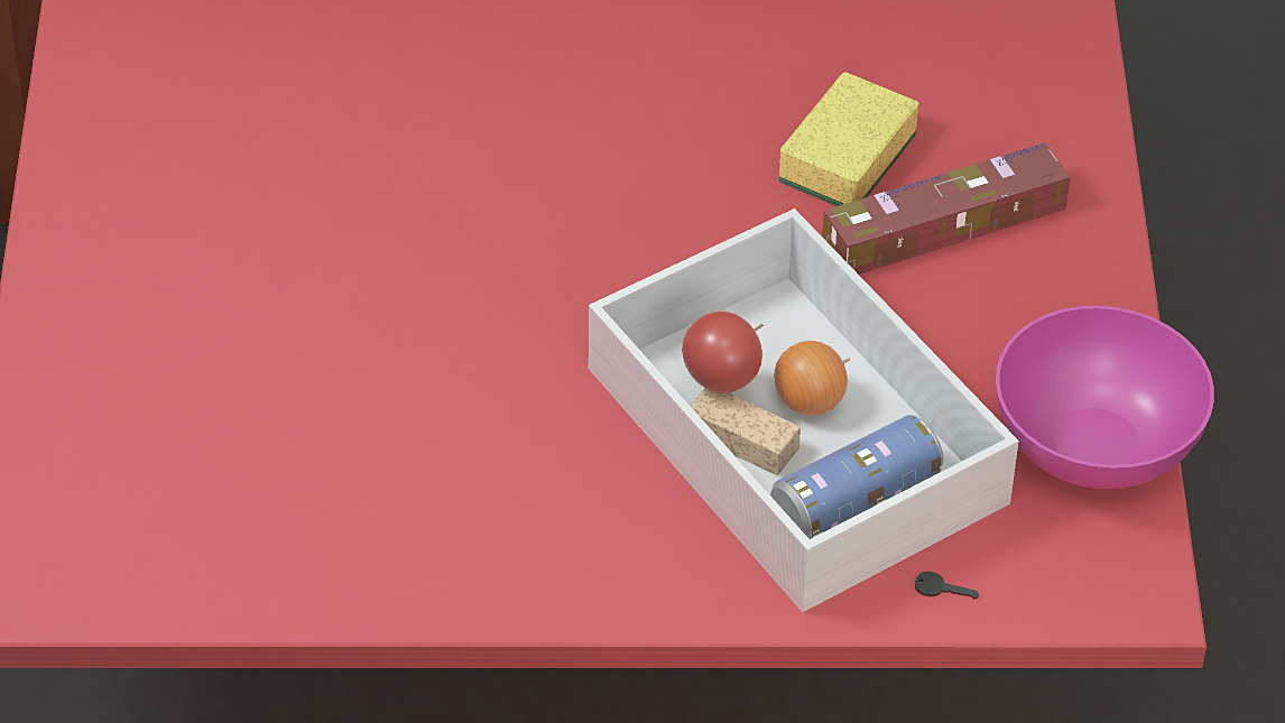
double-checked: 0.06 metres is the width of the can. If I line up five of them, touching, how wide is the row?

That would be 0.3 metres.

